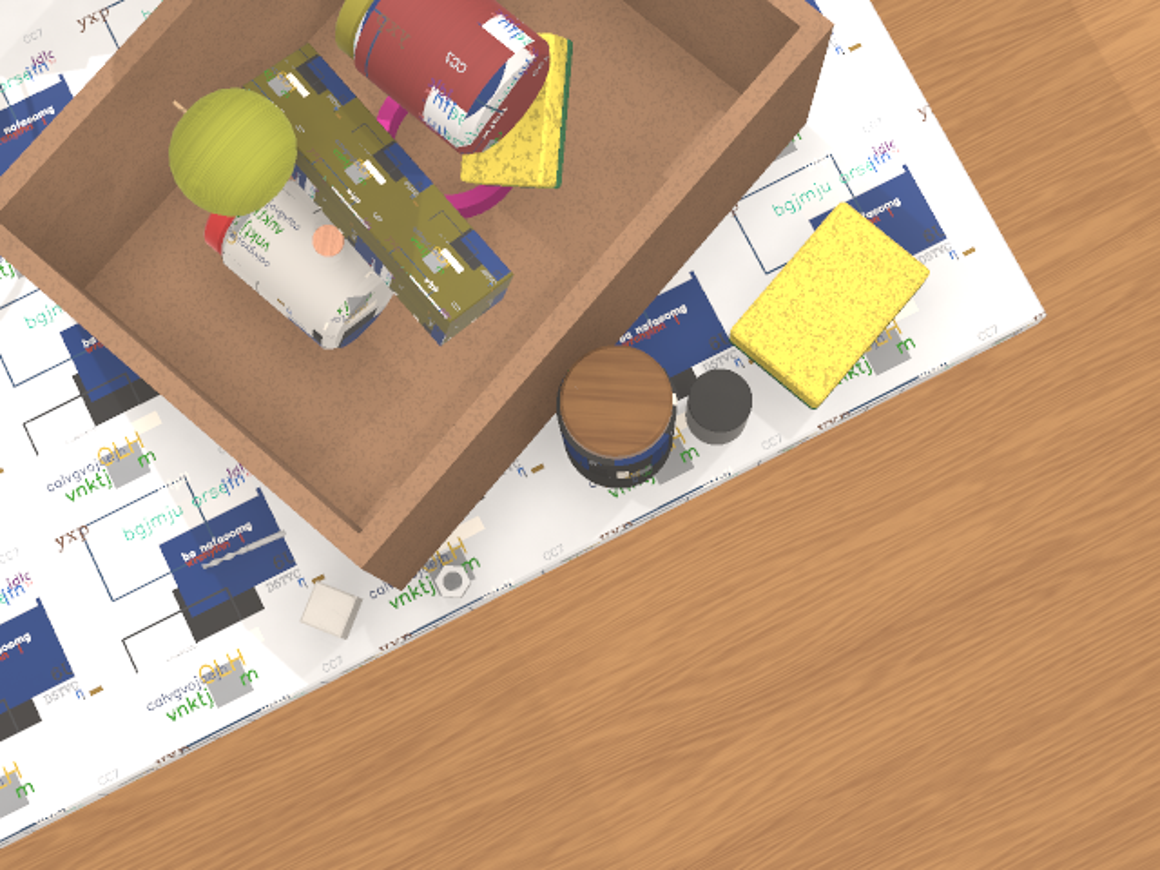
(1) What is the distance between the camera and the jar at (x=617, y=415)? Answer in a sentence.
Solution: I'd say 101.9 cm.
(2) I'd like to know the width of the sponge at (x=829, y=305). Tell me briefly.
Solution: 7.4 cm or so.
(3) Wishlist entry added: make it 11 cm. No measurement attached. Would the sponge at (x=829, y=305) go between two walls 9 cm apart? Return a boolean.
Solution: True
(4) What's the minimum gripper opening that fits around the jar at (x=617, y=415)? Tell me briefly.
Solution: The jar at (x=617, y=415): about 6.6 cm.
